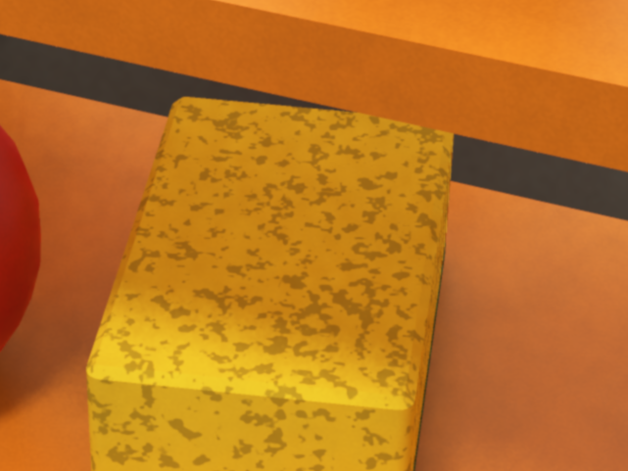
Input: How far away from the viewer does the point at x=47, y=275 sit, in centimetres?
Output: 53.8 cm
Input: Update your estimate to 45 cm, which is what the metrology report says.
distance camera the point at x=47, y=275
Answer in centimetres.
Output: 45 cm
